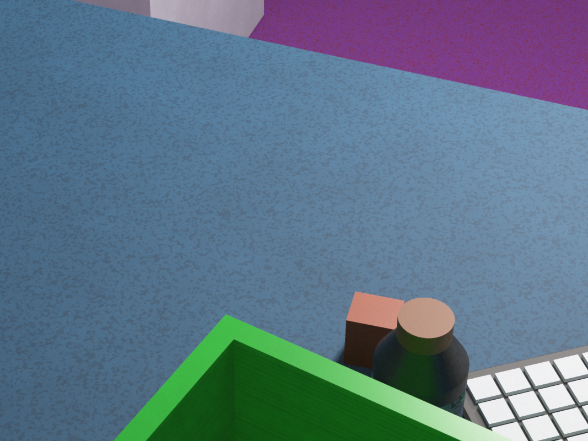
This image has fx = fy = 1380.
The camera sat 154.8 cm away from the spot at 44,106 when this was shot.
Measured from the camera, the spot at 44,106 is 154.8 cm away.
